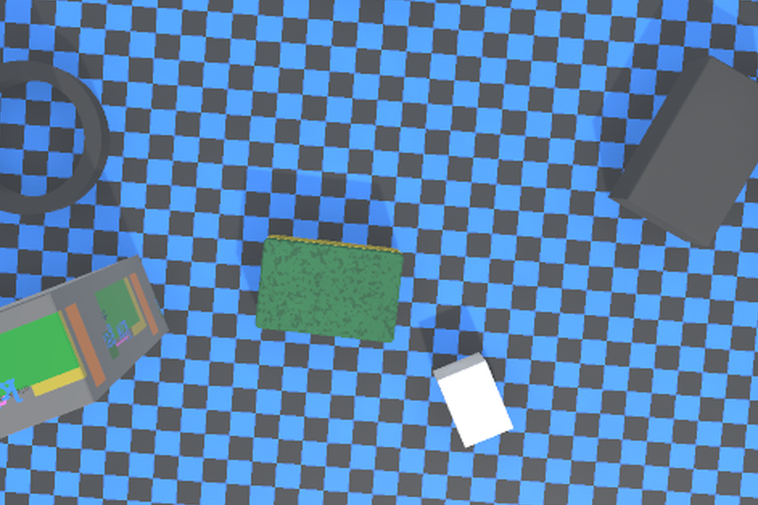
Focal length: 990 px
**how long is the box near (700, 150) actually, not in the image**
10.6 cm

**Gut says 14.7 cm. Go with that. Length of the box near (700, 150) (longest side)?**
10.6 cm

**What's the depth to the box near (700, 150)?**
61.2 cm

